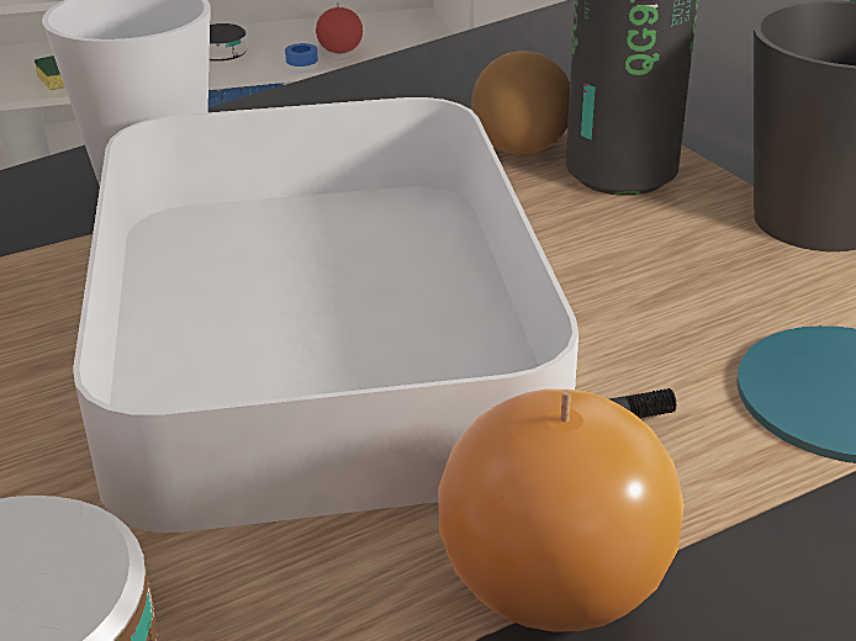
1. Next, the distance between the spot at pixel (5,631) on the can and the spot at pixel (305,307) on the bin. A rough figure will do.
About 23 cm
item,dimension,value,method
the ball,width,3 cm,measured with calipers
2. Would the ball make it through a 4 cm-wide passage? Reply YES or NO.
YES
